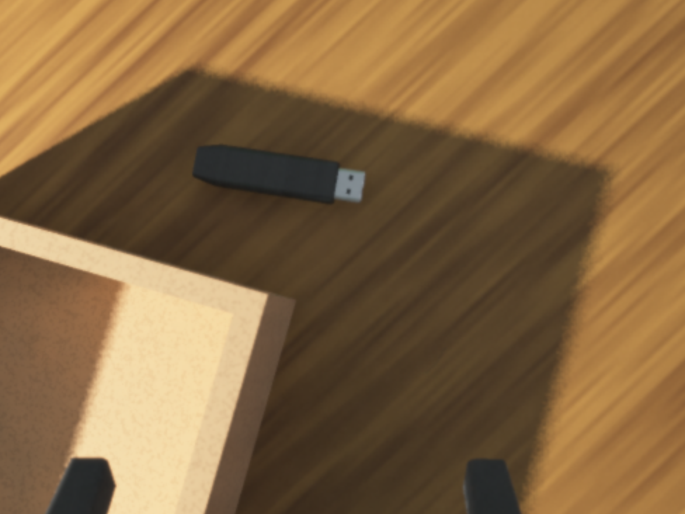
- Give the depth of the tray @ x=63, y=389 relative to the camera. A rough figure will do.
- roughly 0.19 meters
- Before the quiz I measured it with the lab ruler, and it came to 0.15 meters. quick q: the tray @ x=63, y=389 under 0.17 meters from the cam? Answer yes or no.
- yes
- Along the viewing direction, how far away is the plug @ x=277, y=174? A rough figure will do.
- roughly 0.15 meters
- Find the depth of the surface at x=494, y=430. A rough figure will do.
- roughly 0.14 meters
